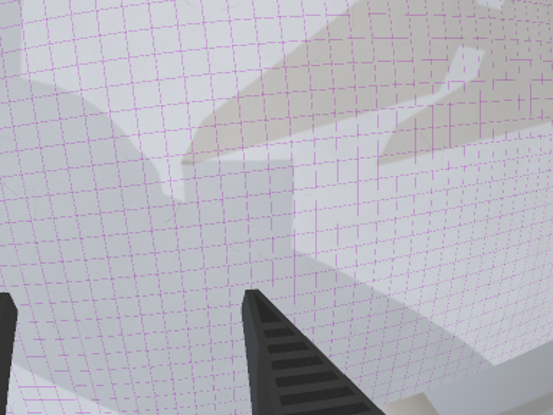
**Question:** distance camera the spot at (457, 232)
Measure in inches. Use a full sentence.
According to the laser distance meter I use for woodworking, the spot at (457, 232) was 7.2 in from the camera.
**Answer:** The depth of the spot at (457, 232) is 7.2 in.

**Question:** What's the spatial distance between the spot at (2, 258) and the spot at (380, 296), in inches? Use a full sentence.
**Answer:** A straight line from the spot at (2, 258) to the spot at (380, 296) would be 6.1 in long.

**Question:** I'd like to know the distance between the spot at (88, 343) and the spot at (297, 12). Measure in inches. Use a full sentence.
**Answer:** The spot at (88, 343) and the spot at (297, 12) are 5.8 in apart.

